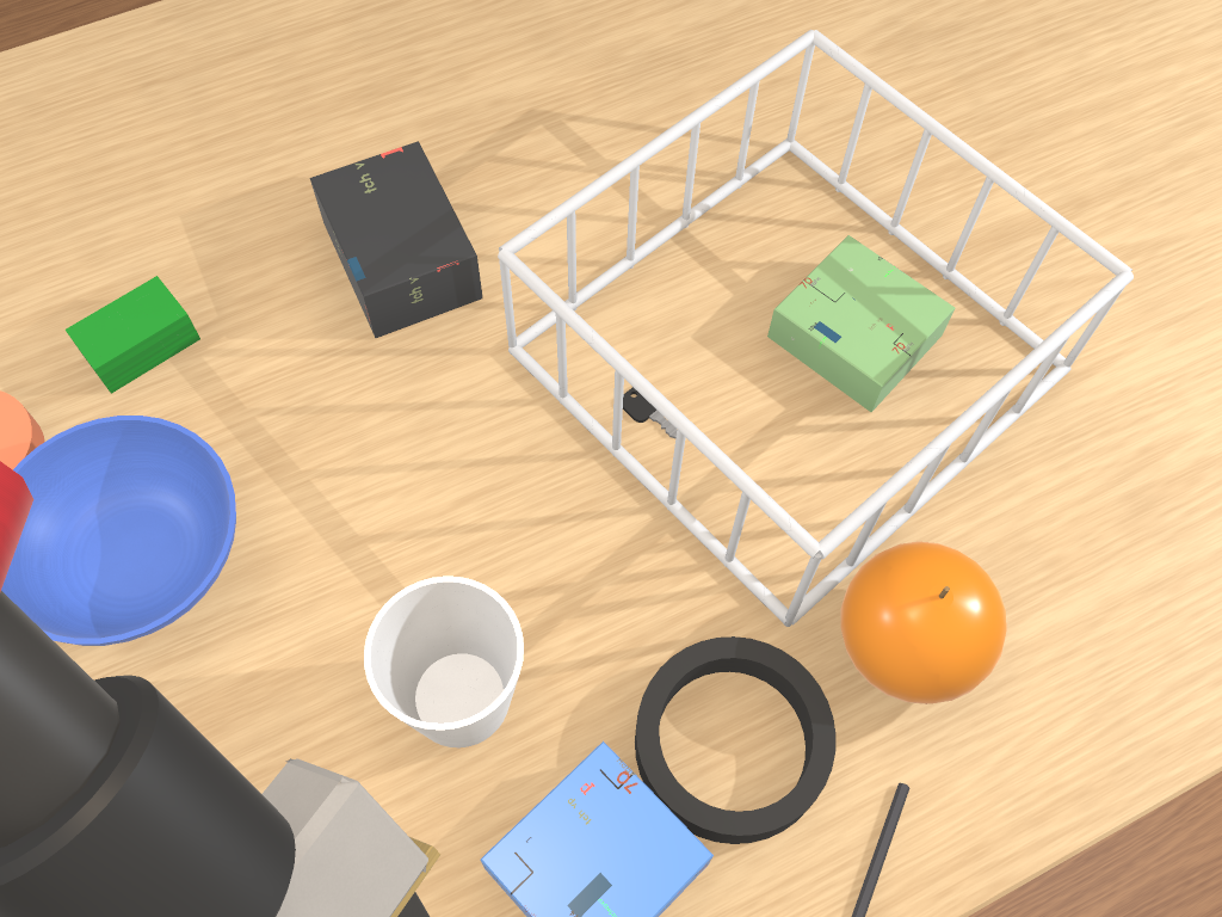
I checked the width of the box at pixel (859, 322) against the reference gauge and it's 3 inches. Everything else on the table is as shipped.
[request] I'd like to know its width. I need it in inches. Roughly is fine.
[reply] 3 inches.
